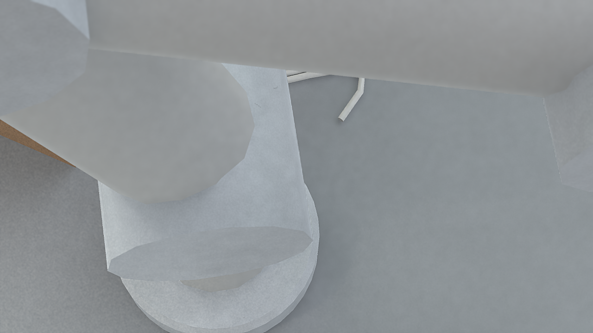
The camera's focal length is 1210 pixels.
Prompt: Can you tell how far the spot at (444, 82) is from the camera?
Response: 35.8 centimetres from the camera.

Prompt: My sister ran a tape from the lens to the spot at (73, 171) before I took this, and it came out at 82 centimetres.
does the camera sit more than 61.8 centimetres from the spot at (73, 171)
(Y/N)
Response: Y

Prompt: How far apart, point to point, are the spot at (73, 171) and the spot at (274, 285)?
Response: I get 16.6 centimetres.

